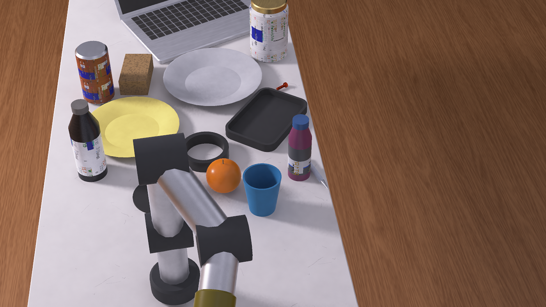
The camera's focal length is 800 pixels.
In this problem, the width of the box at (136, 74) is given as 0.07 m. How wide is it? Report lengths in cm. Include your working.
Actual span = 7.0 cm (your figure)
There's nothing to calculate: the width is 7.0 cm.
